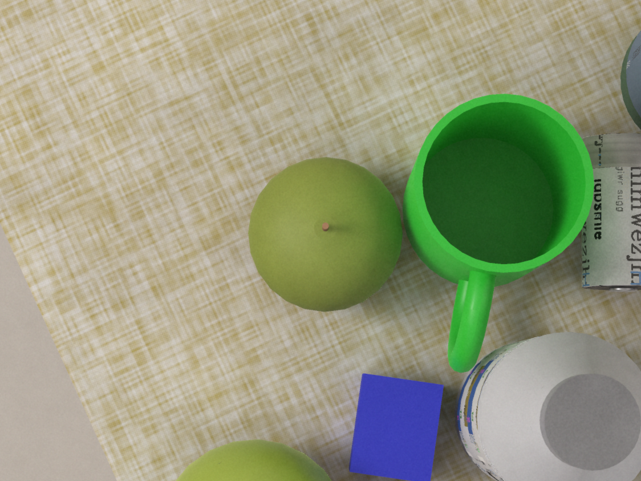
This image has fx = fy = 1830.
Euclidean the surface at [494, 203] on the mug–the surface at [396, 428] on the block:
10 centimetres
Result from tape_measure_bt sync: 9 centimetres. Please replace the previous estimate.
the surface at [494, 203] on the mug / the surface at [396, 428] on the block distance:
9 centimetres
